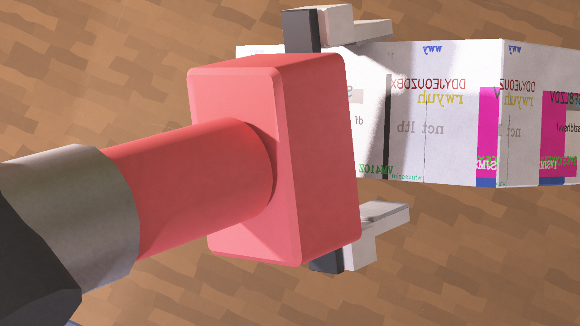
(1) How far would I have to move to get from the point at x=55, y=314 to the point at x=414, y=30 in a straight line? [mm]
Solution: 1234 millimetres
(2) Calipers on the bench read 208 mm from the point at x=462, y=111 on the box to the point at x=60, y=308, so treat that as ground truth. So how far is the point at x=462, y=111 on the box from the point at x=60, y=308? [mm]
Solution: 208 millimetres
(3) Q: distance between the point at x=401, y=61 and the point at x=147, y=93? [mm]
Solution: 1050 millimetres
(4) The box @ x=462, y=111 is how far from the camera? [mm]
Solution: 487 millimetres
